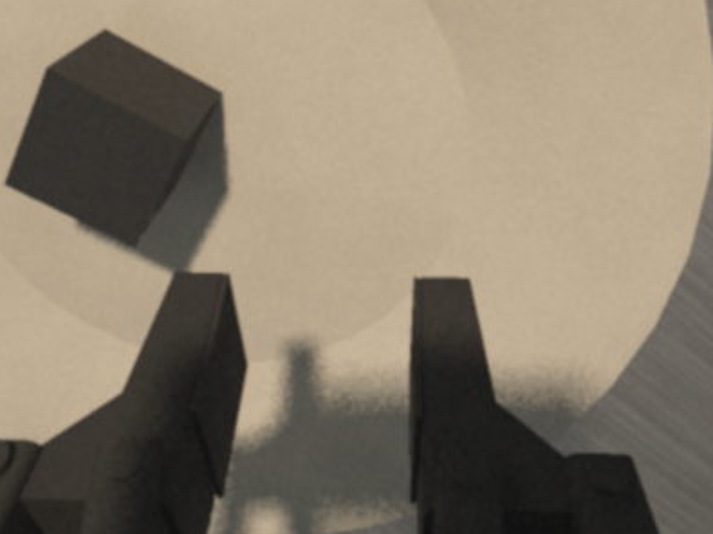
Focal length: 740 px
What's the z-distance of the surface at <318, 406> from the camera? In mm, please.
215

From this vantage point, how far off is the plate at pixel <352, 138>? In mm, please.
175

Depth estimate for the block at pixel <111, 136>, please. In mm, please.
147

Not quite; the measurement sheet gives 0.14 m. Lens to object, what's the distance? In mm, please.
140

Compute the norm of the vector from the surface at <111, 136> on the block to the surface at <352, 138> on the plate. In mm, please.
53

